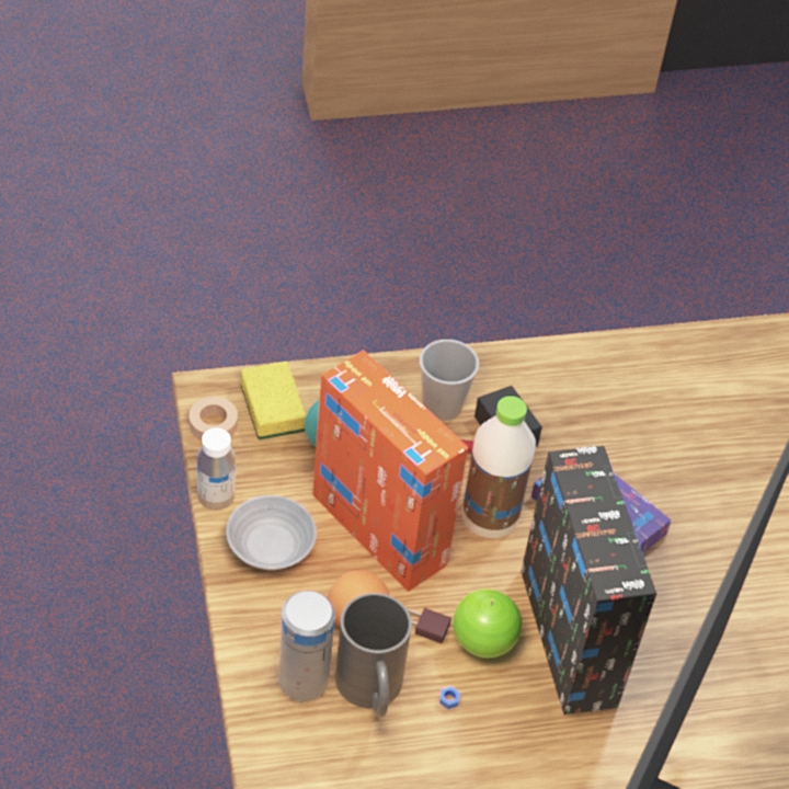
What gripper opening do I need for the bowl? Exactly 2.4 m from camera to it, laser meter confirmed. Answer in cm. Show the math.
Depth: about 240.0 cm (as stated)
Endpoints: (227, 532), (316, 532)
Span in pixels = 316 - 227 = 89 px
Focal length: about 1790 px
Physical span = depth * span in pixels / focal length = 240.0 * 89 / 1790 = 11.9 cm
